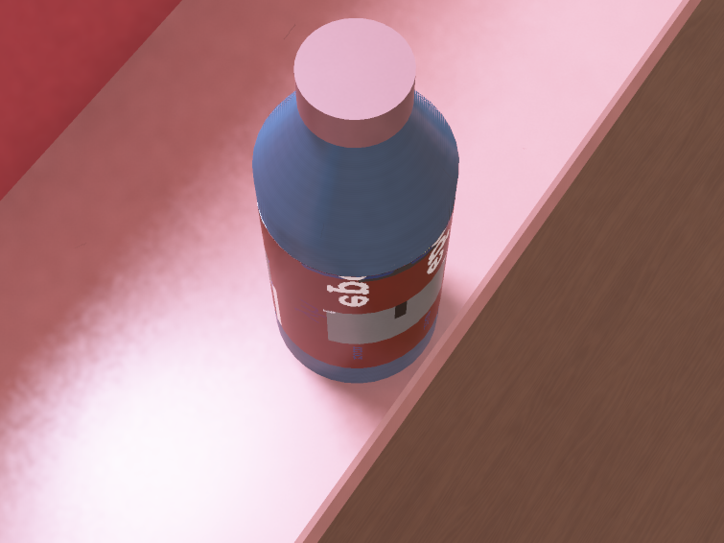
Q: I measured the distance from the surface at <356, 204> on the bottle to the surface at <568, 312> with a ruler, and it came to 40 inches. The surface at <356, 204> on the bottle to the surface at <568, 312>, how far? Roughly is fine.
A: 40 inches
